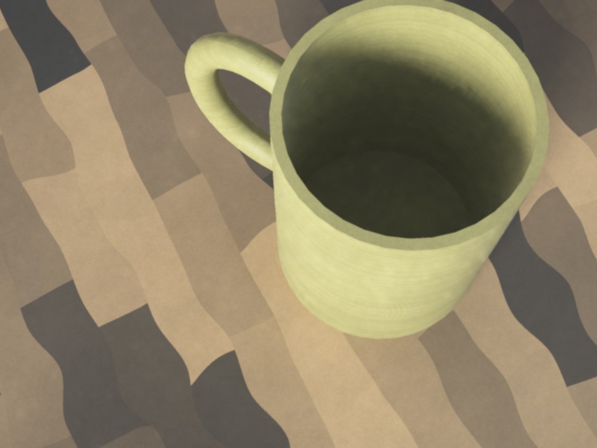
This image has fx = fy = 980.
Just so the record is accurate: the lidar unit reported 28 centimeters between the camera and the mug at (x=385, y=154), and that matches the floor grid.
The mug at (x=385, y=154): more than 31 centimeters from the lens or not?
No
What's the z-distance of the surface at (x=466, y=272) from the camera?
Around 22.1 centimeters
